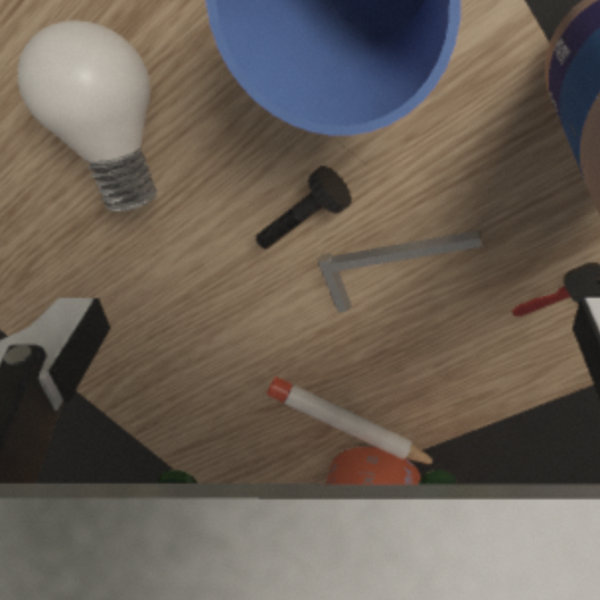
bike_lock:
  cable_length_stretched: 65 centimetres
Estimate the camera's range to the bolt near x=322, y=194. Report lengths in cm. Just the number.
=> 26.1
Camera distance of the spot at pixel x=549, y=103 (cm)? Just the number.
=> 22.9
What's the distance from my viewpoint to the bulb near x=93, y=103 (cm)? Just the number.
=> 23.8
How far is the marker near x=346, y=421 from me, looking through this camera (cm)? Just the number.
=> 36.9
